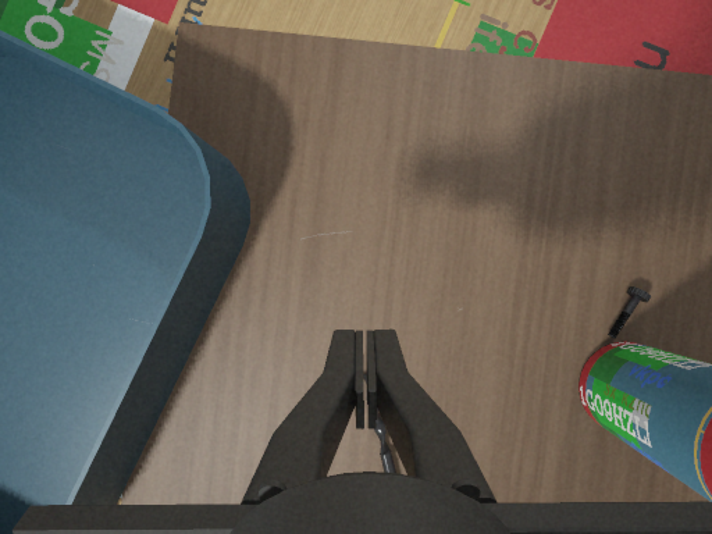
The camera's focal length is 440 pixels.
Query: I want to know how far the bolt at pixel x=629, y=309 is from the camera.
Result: 25.1 centimetres
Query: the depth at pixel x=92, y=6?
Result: 27.3 centimetres
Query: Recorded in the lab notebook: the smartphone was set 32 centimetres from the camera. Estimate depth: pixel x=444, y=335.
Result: 26.3 centimetres
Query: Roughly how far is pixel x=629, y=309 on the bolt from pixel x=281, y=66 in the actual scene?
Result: 25 centimetres
